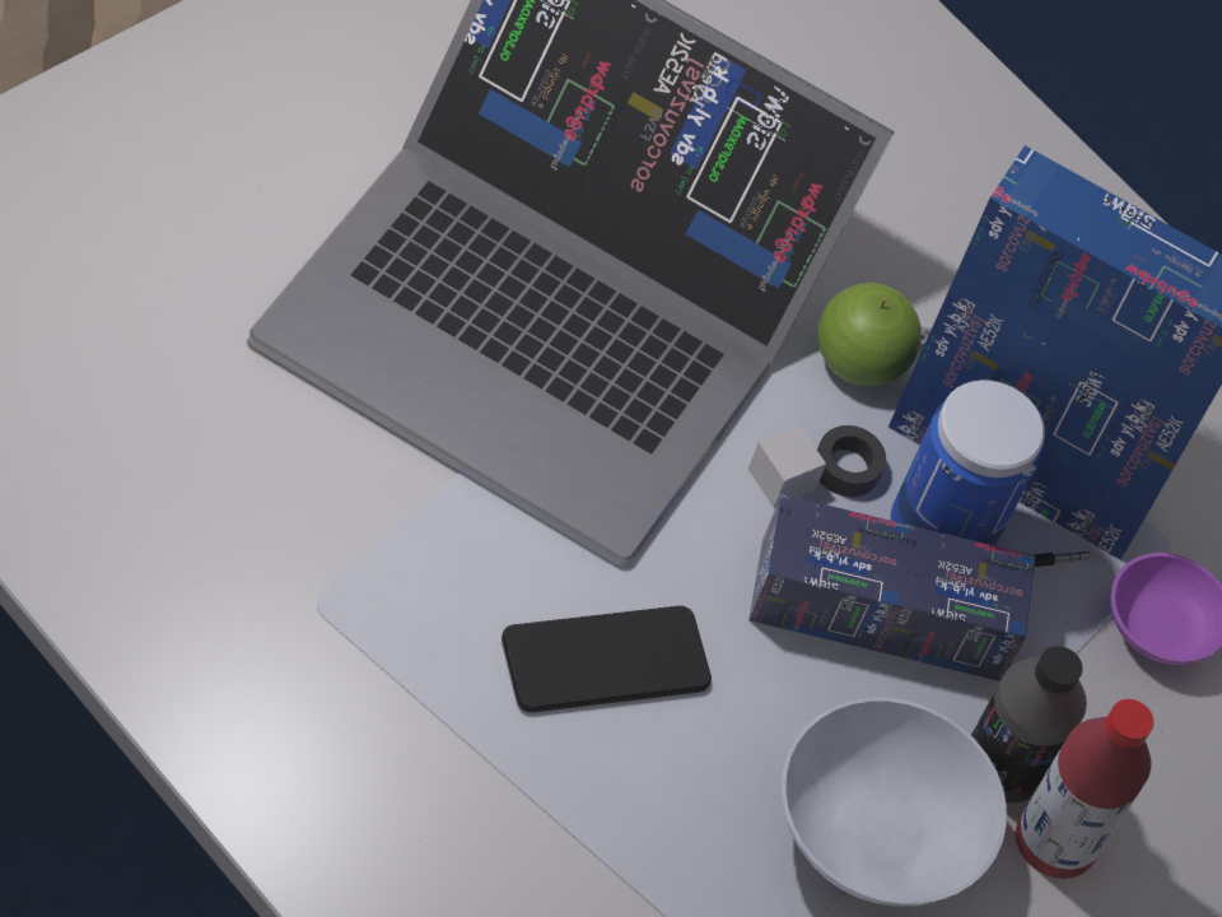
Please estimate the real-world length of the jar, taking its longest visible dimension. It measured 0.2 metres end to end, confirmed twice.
0.2 metres

